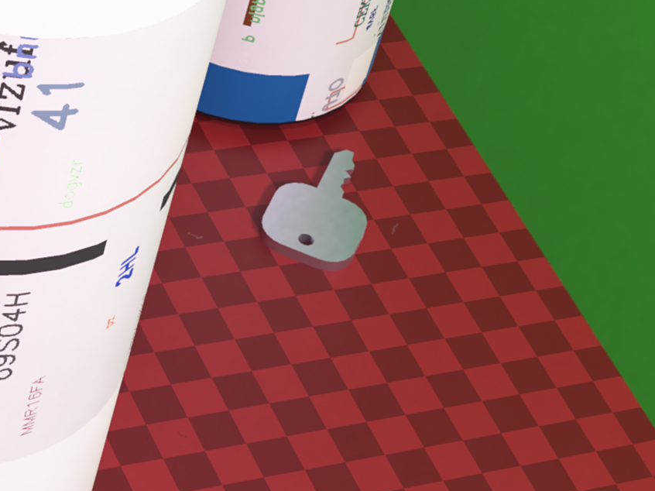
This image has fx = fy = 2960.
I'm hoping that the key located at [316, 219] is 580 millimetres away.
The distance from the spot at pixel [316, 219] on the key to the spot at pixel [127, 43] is 208 millimetres.
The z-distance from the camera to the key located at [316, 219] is 732 millimetres.
